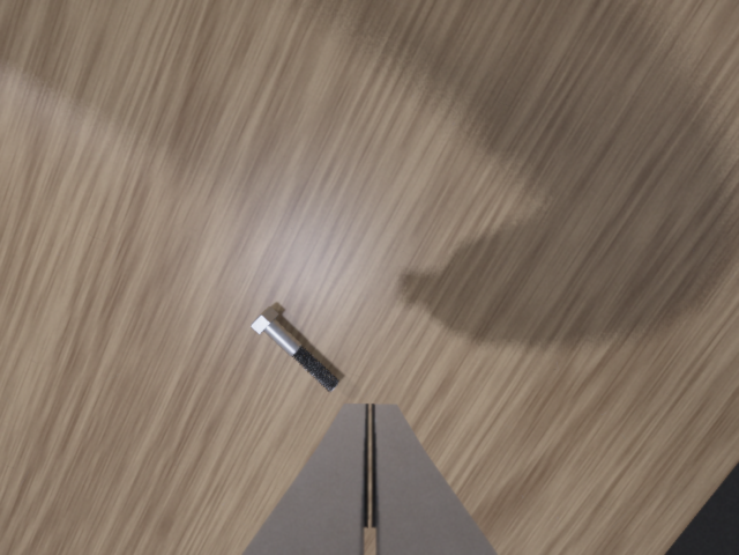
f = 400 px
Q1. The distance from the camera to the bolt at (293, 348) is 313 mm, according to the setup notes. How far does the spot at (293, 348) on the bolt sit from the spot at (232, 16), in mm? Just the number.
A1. 251

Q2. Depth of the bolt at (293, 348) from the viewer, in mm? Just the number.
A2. 313

